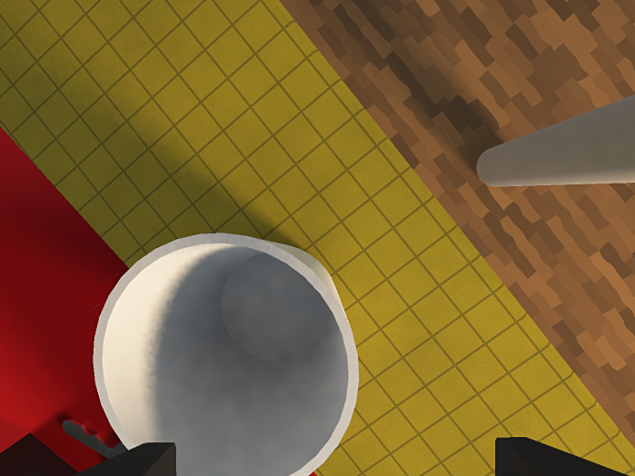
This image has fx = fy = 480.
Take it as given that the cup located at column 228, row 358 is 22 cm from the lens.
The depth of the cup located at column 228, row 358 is 22 cm.
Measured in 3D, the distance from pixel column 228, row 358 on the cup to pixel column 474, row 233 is 103 cm.
